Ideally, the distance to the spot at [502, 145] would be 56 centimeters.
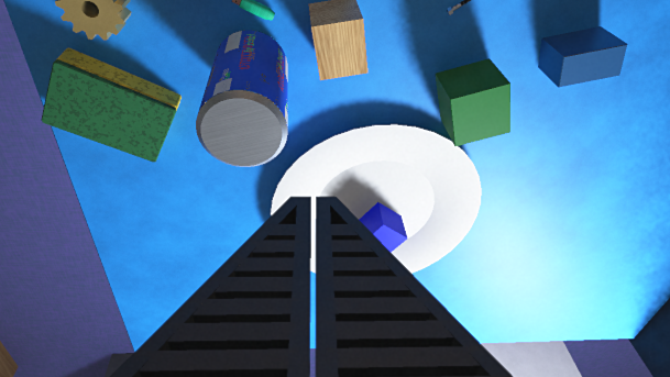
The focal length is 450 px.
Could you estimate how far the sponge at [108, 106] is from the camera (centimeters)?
It's roughly 39.9cm from the lens.

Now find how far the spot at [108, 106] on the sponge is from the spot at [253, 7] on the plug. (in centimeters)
Around 15.7cm.

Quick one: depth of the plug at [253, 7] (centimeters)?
I'd estimate 37.7cm.

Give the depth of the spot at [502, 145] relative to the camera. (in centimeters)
Roughly 50.3cm.

